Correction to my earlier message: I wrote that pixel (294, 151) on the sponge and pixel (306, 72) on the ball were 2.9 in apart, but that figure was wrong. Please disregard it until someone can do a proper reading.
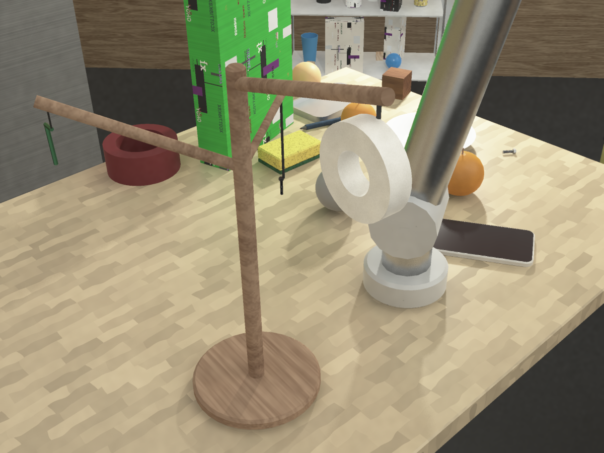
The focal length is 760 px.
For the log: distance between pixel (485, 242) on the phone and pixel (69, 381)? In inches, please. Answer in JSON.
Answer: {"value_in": 21.6}
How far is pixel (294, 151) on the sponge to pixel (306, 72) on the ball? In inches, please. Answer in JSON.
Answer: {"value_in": 10.6}
